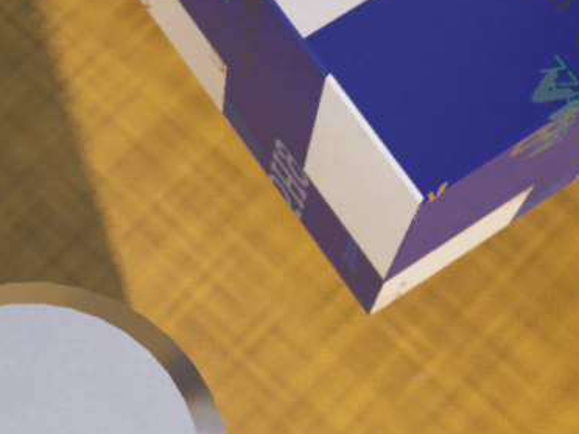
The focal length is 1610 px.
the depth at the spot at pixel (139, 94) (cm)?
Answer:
That's 36.2 cm.
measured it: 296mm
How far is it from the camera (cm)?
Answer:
The camera is 29.6 cm from the spot at pixel (139, 94).
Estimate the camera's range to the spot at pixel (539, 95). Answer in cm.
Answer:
23.3 cm from the camera.
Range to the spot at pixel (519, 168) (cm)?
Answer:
25 cm from the camera.
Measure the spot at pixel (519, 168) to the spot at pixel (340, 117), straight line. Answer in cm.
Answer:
Straight line: 3.2 cm.
